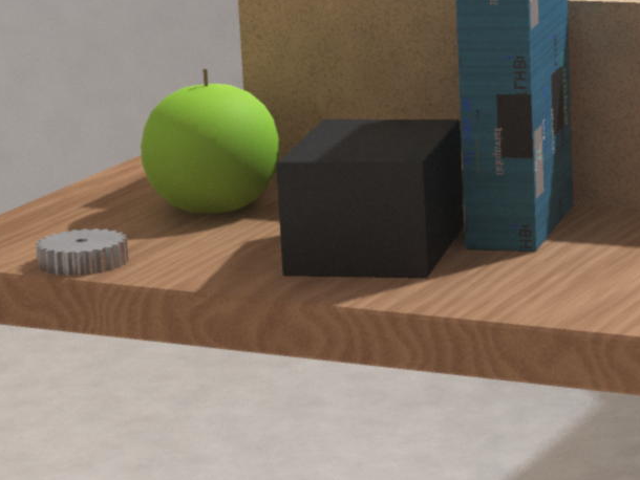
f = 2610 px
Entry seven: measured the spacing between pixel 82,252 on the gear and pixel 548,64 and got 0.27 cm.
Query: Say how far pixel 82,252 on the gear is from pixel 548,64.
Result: 0.27 cm can't be right. It looks like about 0.27 m.
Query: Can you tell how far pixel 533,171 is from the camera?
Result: It's roughly 1.4 m from the lens.
